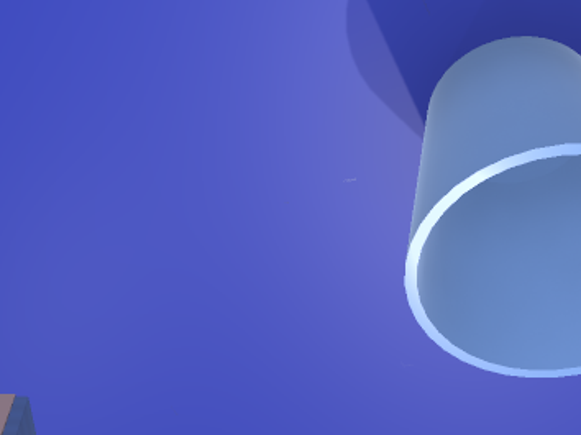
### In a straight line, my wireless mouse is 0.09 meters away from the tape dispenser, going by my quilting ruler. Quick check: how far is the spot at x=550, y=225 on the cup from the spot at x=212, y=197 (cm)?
about 11.2 centimeters

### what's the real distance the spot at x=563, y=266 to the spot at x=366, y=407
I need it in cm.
about 13.2 centimeters

